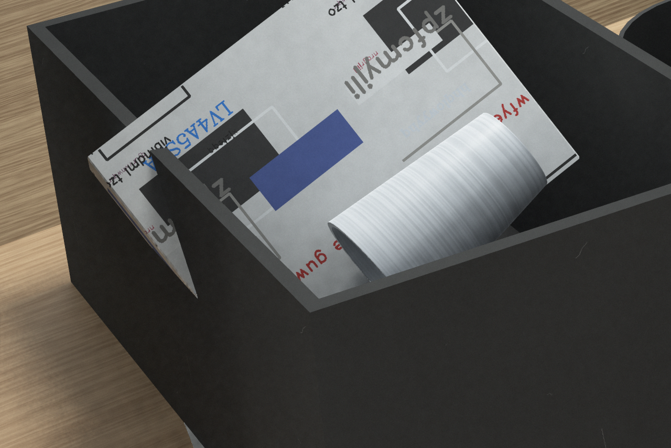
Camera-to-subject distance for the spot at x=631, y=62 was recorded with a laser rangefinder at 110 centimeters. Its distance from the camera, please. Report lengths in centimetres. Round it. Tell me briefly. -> 110 centimeters, going by the figure you gave.
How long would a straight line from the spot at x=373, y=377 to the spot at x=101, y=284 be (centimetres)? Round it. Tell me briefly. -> It comes to 32 centimeters.
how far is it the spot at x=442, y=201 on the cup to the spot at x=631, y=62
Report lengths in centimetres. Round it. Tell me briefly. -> I get 16 centimeters.
